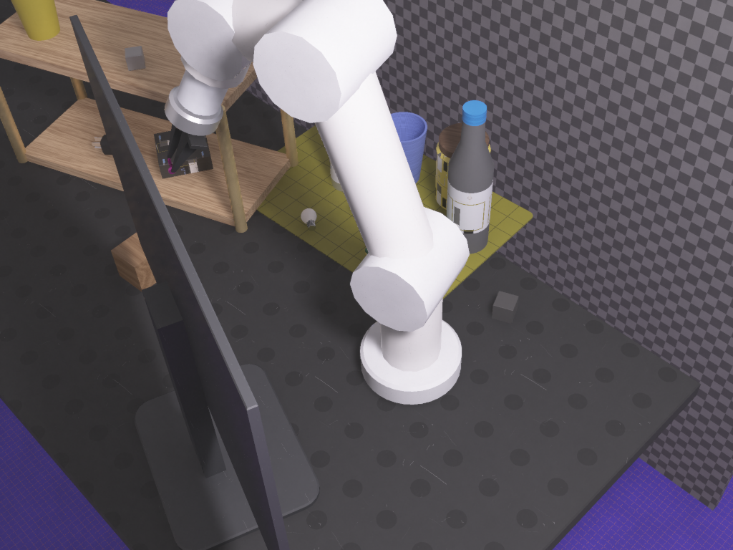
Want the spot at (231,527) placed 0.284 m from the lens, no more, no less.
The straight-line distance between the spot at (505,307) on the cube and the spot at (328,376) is 0.244 m.
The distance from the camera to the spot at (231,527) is 1.003 m.
